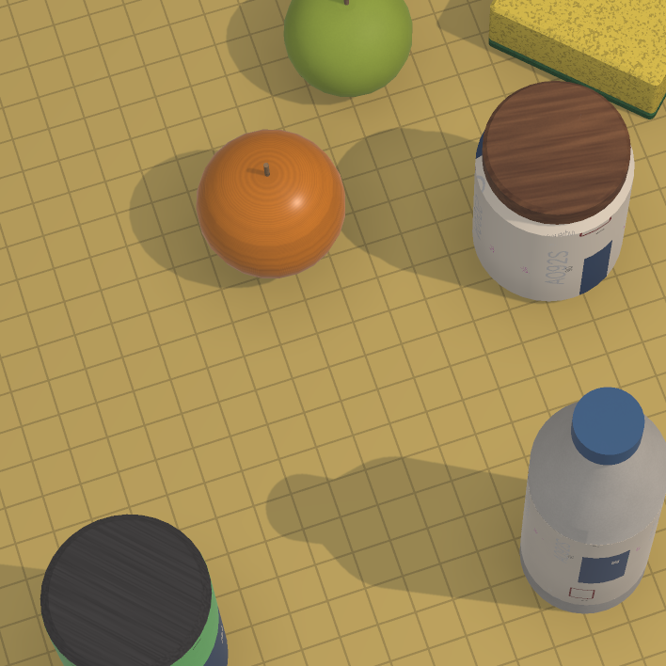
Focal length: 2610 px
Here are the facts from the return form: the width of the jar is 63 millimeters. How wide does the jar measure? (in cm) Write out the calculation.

Real size ≈ 6.3 cm (given)
No estimate is needed, so the answer is 6.3 cm.
